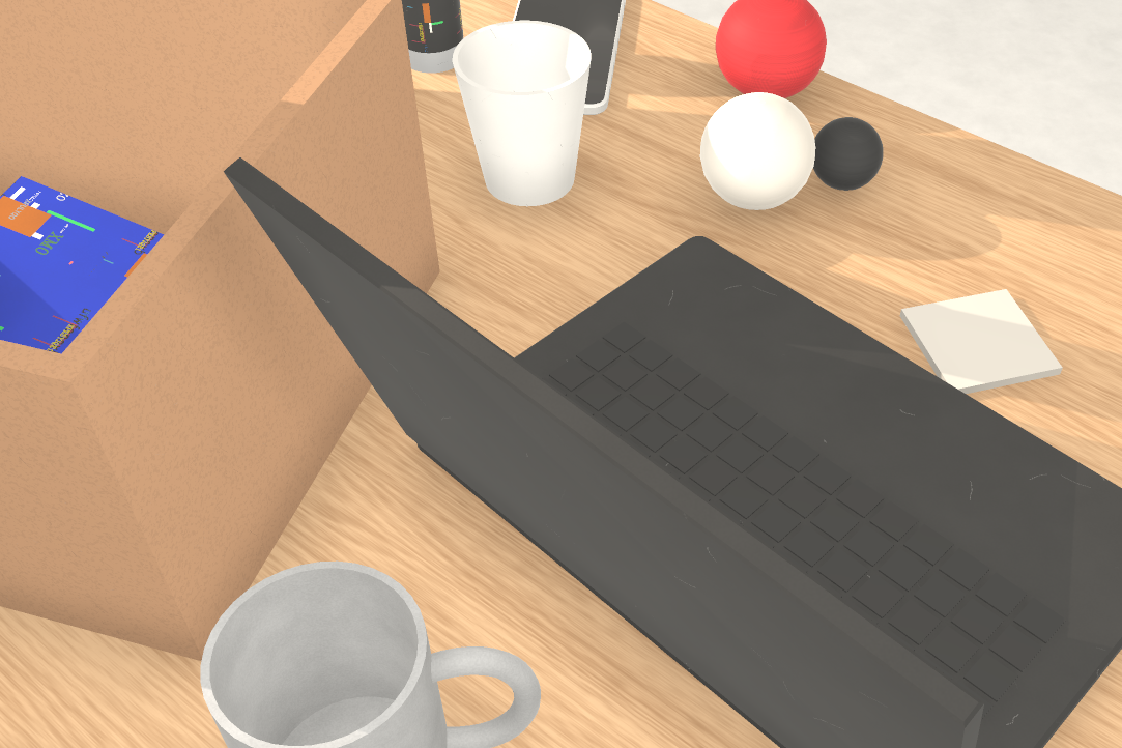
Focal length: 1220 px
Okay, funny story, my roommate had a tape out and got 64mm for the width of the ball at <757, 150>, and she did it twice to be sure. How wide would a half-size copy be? 32mm.
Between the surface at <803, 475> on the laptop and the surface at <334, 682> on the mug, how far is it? ~229mm.
